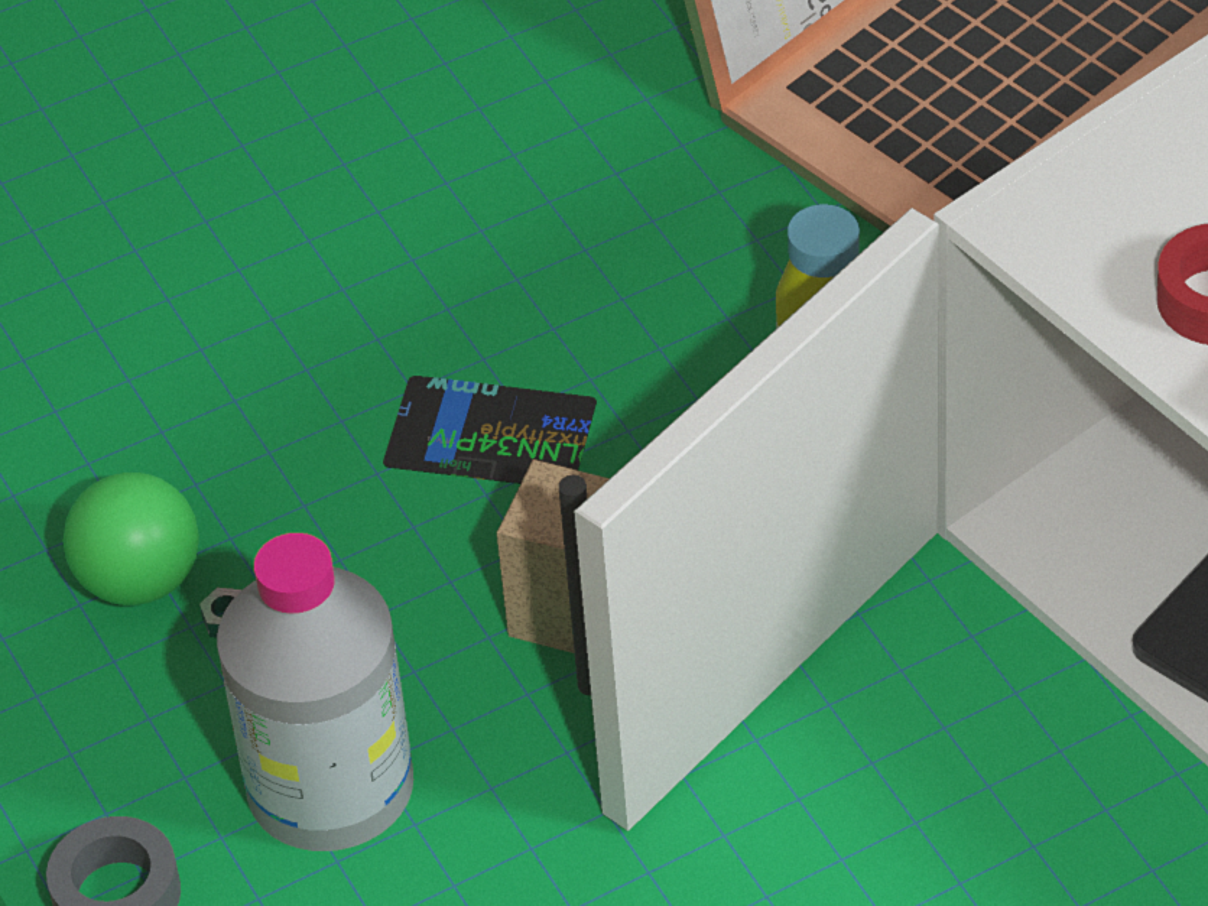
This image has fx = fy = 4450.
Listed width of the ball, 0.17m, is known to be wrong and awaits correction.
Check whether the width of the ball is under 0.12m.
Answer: yes
